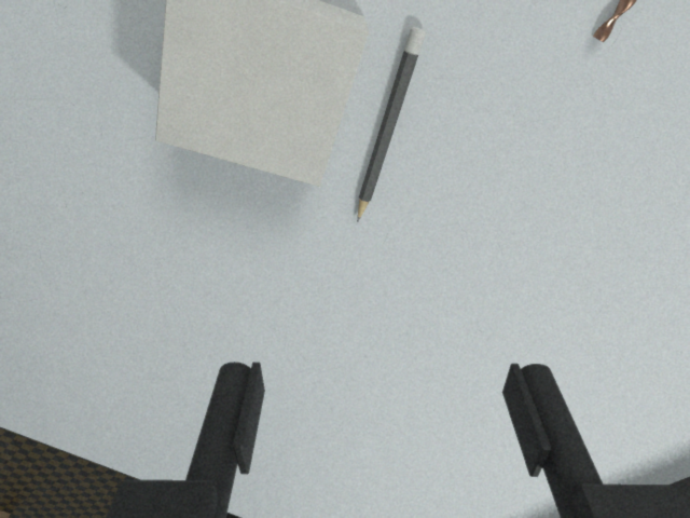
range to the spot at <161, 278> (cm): 41
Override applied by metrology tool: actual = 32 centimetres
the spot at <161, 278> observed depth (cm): 32
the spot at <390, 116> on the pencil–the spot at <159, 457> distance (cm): 41
